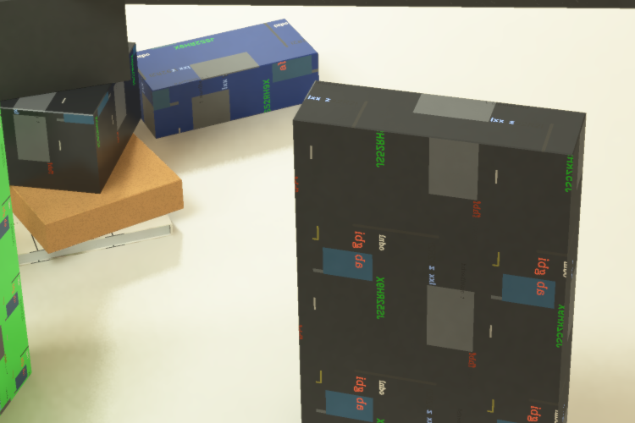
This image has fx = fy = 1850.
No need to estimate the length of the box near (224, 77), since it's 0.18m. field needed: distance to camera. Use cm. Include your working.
Physical size = 18.0 cm (your figure)
Edges: (140, 96), (317, 56)
Size in the image = sqrt((317 - 140)**2 + (96 - 56)**2) = 181 px
Distance = focal length * physical size / size in the image = 1850 * 18.0 / 181 = 184.0 cm
